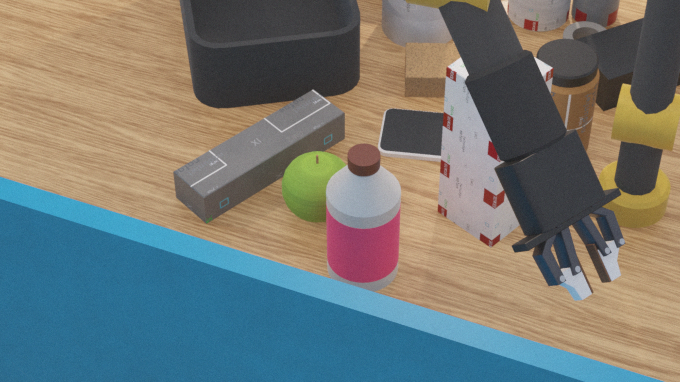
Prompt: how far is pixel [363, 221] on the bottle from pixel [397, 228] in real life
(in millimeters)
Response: Roughly 49 mm in a straight line.

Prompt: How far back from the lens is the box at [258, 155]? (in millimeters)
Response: Around 1523 mm.

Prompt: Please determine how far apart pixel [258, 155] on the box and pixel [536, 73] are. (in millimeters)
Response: Roughly 535 mm.

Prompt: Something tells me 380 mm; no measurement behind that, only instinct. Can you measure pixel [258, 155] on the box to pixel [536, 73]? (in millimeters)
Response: 535 mm or so.

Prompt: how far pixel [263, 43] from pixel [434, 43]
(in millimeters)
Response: About 204 mm.

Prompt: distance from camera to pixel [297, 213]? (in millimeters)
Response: Its depth is about 1484 mm.

